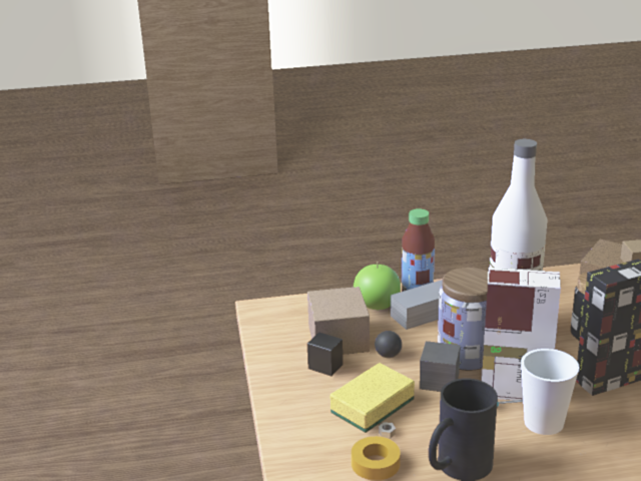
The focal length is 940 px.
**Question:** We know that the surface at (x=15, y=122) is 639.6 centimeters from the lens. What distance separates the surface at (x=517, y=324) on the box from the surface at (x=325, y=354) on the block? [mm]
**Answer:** The vector from the surface at (x=517, y=324) on the box to the surface at (x=325, y=354) on the block has a length of 348 mm.

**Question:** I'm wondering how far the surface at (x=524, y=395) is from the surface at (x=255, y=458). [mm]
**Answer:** The segment joining the surface at (x=255, y=458) and the surface at (x=524, y=395) has a length of 1894 mm.

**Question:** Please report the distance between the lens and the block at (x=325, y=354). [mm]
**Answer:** The block at (x=325, y=354) is at a depth of 1677 mm.

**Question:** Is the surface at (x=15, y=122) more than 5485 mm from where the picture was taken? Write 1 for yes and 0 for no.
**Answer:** 1

